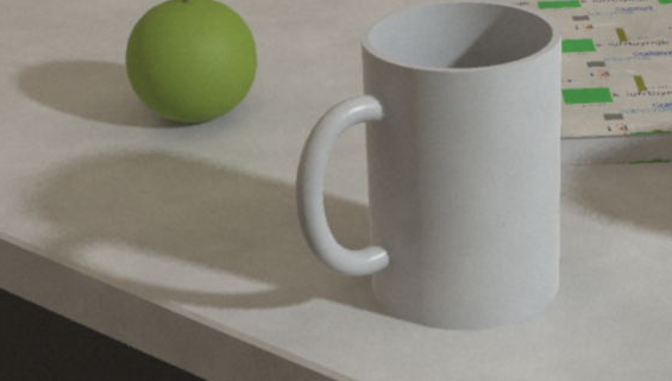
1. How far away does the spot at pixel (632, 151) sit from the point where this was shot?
0.773 m
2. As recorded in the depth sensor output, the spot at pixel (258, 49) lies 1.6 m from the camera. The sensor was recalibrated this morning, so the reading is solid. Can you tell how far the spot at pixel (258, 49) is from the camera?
1.6 m
